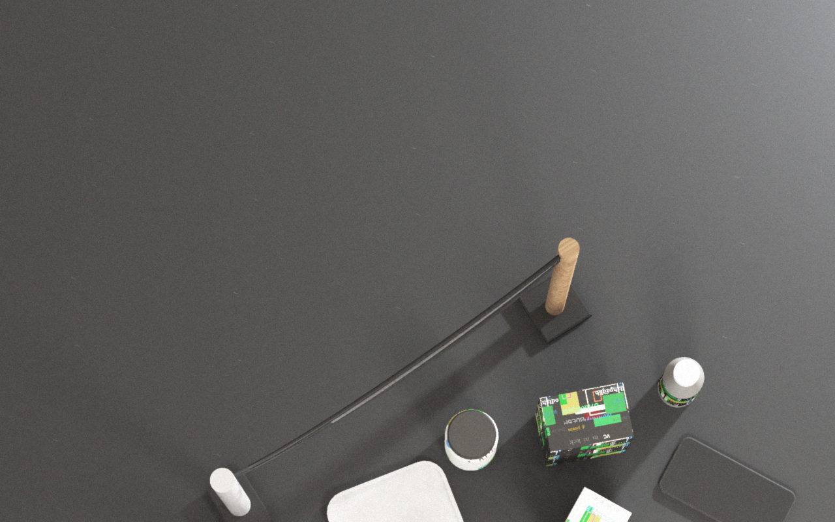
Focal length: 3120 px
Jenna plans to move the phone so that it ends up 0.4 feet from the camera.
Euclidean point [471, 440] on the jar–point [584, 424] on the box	0.5 feet
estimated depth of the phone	12.3 feet
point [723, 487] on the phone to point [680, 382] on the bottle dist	0.6 feet
